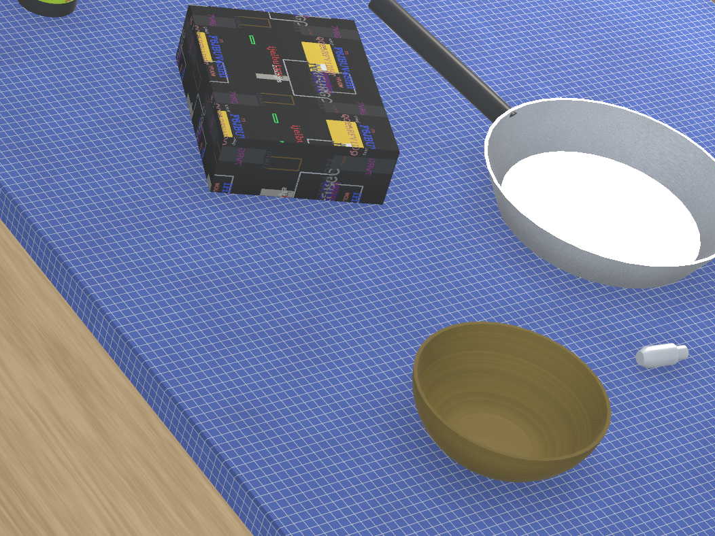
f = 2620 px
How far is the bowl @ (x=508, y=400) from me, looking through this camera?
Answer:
2.09 metres
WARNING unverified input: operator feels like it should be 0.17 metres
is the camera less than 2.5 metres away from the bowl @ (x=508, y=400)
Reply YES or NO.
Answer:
YES
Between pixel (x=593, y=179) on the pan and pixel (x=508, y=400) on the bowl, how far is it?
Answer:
0.35 metres
